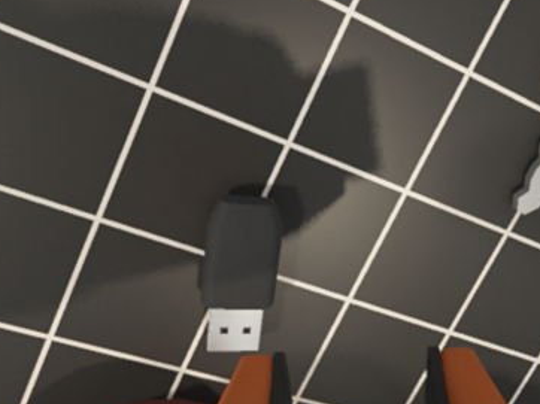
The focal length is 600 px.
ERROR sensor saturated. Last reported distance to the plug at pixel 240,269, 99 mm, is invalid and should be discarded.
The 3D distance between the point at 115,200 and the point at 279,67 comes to 46 mm.
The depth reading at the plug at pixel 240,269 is 137 mm.
